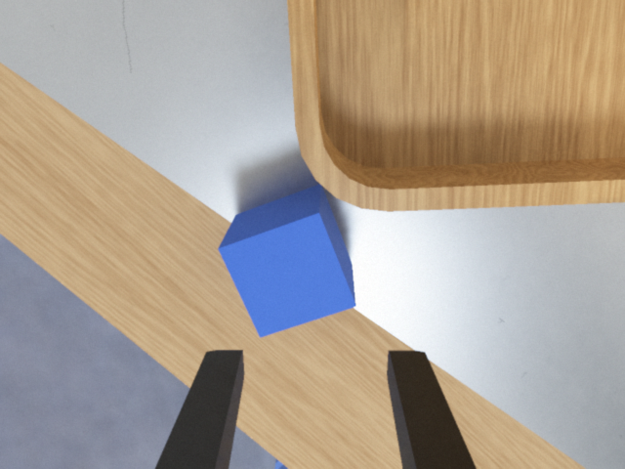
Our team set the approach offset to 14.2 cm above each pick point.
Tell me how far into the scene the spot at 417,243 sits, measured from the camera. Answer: 23.1 cm.
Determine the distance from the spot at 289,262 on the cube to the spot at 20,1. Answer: 13.8 cm.
